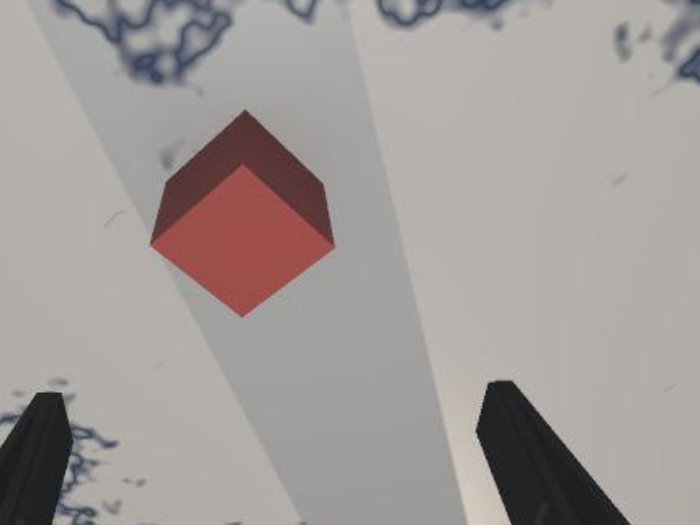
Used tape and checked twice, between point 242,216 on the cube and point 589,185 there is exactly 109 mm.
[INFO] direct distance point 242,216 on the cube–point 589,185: 109 mm
